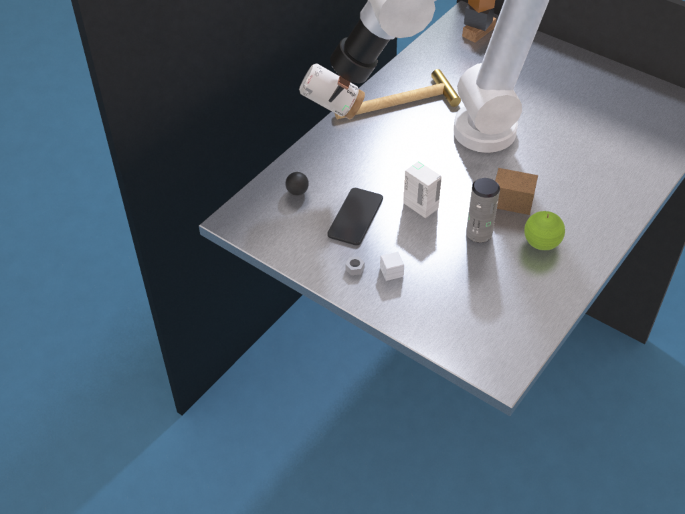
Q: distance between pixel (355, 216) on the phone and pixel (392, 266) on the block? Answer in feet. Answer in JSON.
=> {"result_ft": 0.6}
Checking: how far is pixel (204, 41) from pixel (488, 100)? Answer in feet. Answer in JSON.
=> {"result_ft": 2}
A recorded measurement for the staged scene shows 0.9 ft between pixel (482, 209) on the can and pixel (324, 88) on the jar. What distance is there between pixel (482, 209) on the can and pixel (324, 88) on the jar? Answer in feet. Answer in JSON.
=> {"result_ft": 0.9}
